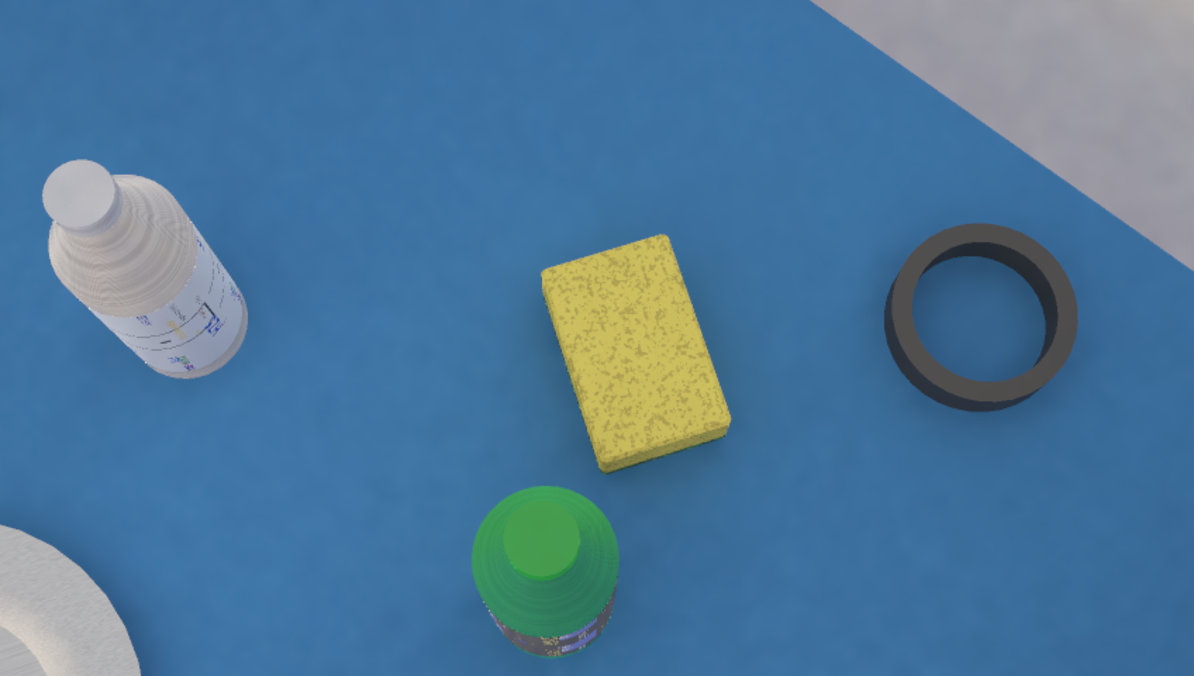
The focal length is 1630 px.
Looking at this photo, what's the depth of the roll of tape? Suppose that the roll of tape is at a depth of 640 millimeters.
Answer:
640 millimeters
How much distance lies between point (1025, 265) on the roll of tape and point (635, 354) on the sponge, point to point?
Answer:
~160 millimeters
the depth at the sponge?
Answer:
~613 millimeters
